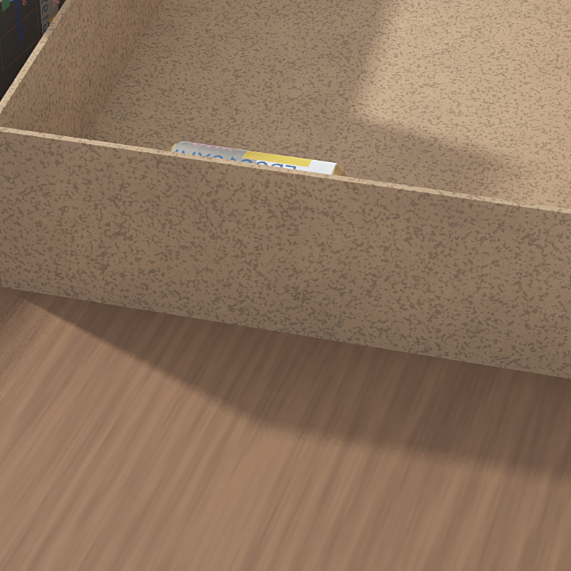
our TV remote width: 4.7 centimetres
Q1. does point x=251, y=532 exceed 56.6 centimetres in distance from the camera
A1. yes

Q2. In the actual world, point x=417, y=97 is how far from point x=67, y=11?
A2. about 28.2 centimetres

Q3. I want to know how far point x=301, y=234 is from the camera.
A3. about 88 centimetres

